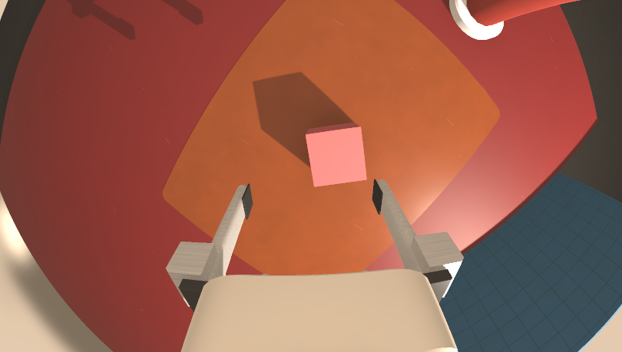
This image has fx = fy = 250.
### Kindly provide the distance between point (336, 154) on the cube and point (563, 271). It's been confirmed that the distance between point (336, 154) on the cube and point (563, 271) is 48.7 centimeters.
48.7 centimeters

